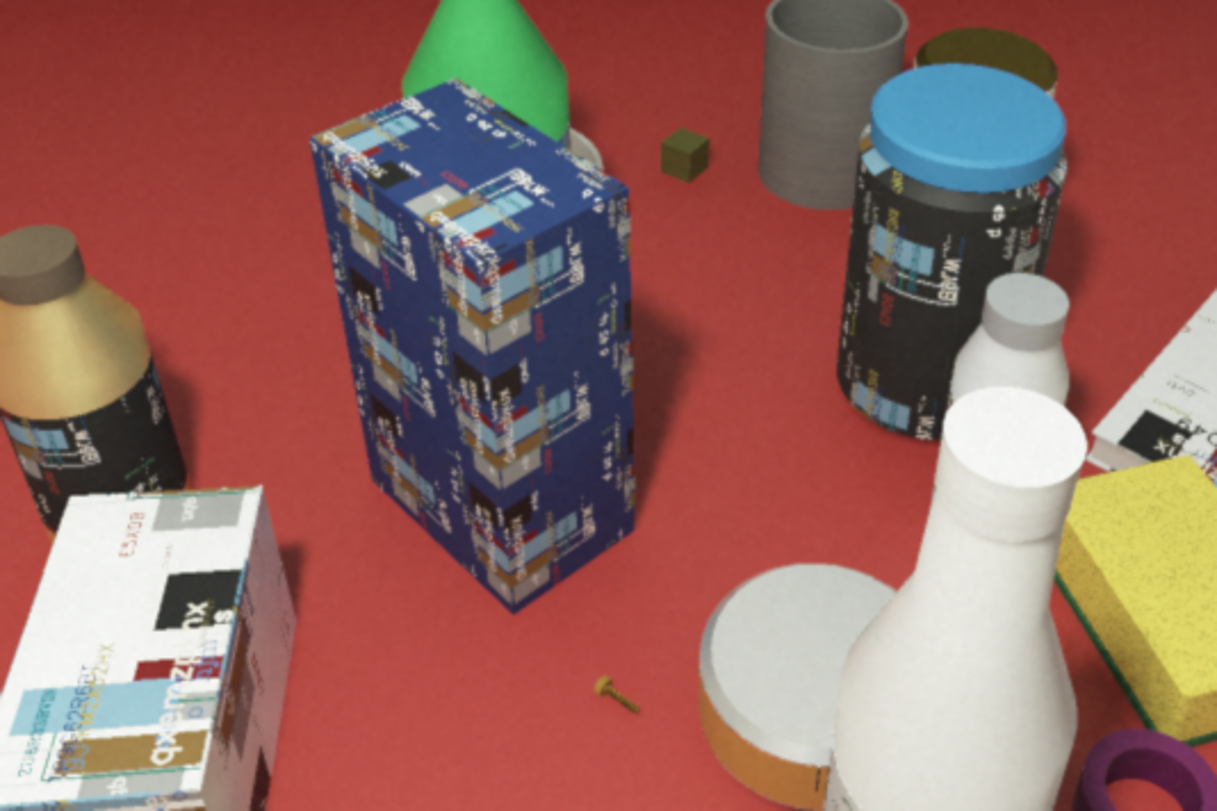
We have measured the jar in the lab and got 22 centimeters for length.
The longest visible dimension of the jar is 22 centimeters.
